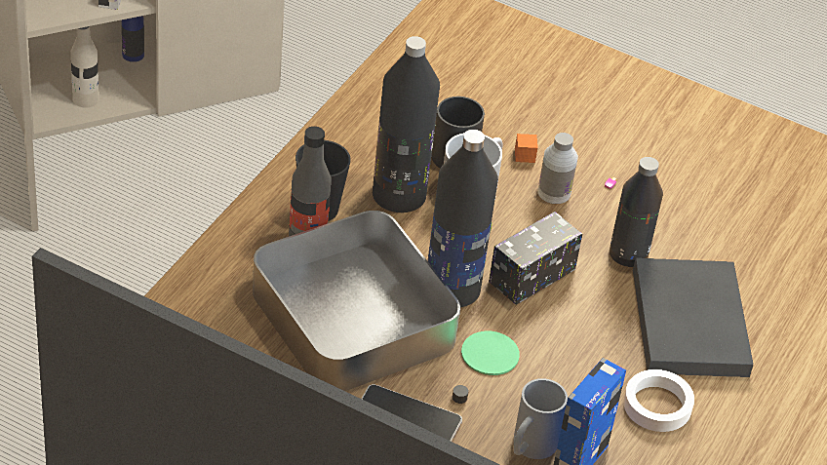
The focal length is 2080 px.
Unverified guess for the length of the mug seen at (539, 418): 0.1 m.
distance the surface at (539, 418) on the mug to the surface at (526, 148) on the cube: 0.64 m
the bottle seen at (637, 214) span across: 0.06 m
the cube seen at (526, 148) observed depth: 3.43 m
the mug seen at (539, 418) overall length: 0.11 m
